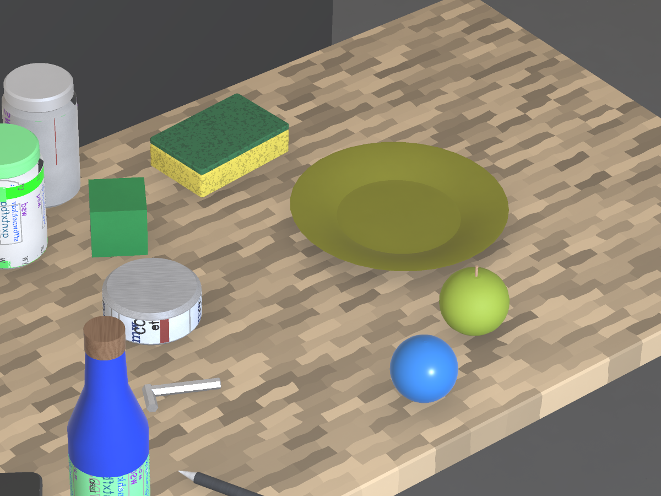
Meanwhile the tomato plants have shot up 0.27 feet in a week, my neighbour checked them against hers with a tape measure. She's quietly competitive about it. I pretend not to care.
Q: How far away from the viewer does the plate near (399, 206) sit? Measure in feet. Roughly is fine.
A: 8 feet
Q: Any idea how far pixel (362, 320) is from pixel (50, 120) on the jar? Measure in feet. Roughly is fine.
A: 1 foot
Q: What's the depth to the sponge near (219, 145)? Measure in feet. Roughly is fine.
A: 8 feet
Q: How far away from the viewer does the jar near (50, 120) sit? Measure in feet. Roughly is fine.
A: 8 feet
